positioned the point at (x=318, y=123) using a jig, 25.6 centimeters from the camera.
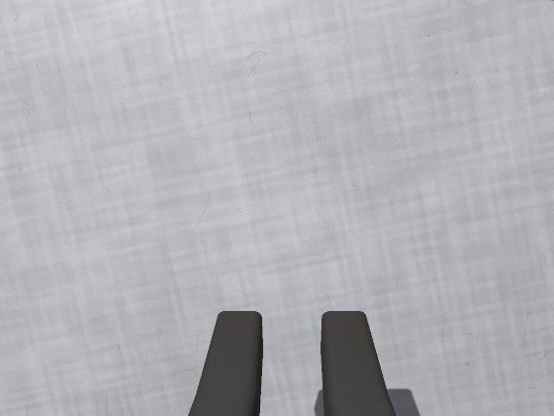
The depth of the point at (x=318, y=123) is 25.6 centimeters.
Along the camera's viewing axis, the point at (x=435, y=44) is 25.1 centimeters out.
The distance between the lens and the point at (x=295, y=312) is 26.4 centimeters.
